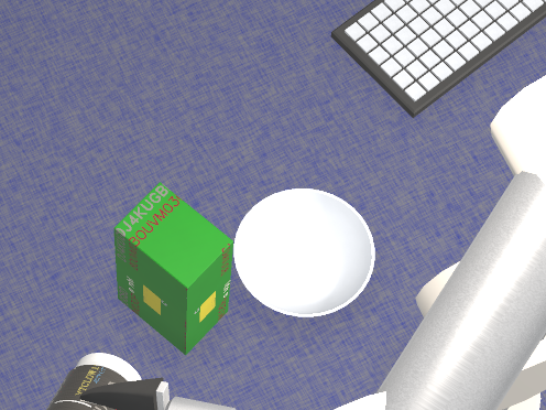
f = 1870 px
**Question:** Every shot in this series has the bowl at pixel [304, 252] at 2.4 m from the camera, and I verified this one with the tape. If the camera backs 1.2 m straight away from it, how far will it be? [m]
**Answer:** 3.6 m.

